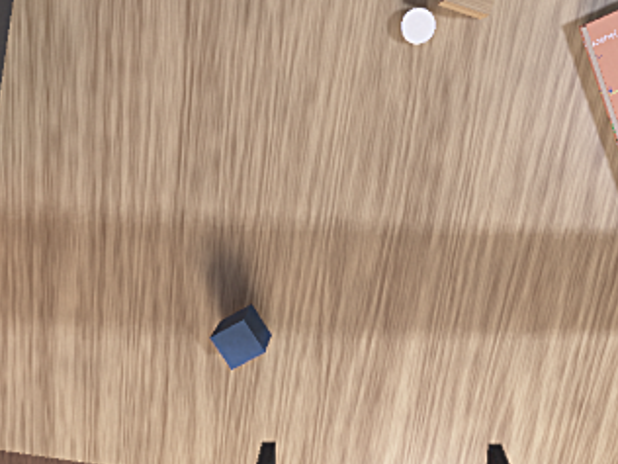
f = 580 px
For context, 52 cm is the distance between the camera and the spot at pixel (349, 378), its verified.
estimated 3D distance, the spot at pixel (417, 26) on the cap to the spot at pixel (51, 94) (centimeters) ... 29.4
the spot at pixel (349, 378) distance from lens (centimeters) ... 52
